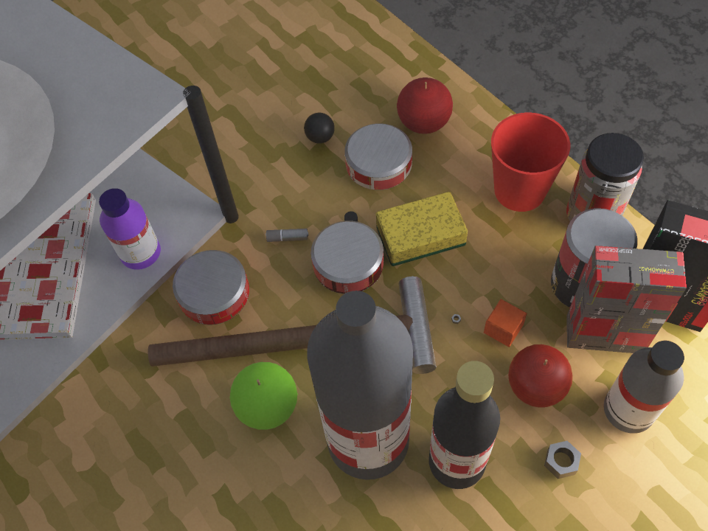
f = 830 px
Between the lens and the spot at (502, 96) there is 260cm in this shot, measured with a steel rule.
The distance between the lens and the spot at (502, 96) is 260cm.
